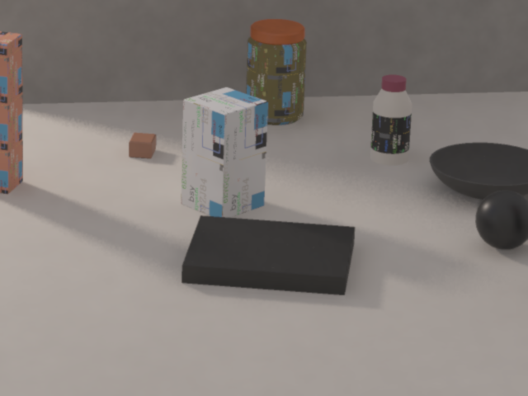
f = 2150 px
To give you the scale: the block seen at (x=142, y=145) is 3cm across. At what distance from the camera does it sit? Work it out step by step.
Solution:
True size = 3.0 cm (as stated)
Opposite edges: (129, 146), (155, 146)
Apparent size = 155 - 129 = 26 px
Distance = focal length * true size / apparent size = 2150 * 3.0 / 26 = 248.1 cm
